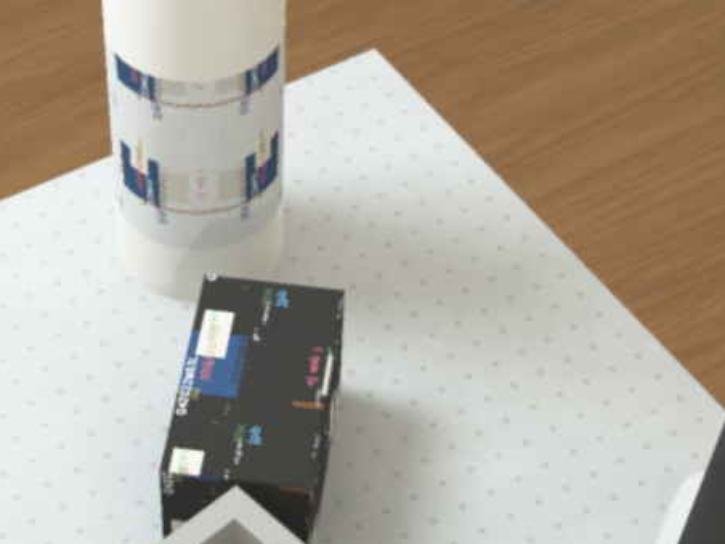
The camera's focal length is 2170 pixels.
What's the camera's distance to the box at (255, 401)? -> 99.9 centimetres.
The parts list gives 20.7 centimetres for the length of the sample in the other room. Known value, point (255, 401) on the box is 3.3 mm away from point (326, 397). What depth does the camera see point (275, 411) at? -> 99.5 centimetres.
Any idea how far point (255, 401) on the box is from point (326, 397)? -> Roughly 3.3 centimetres. The 3.3 mm figure must have the wrong number or unit.
